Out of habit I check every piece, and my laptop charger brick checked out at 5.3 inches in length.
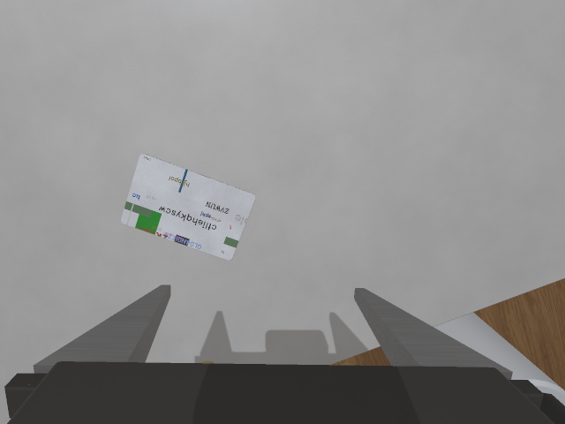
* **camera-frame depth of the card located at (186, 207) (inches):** 9.8
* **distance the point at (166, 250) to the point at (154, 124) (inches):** 3.6
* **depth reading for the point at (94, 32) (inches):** 8.5
